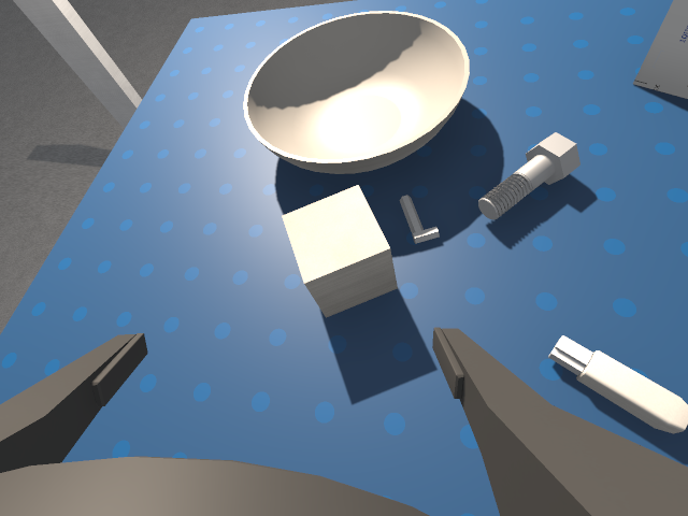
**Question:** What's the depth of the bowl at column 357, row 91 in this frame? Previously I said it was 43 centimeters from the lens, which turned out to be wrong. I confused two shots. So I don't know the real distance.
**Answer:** 32.8 centimeters

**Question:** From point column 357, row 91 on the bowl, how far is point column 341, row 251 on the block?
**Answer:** 18.3 centimeters

